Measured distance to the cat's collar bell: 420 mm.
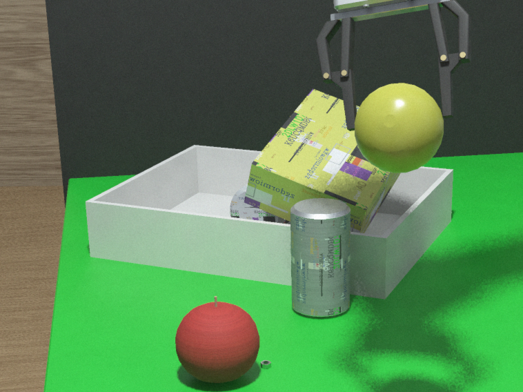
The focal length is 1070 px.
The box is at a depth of 1275 mm.
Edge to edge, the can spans 64 mm.
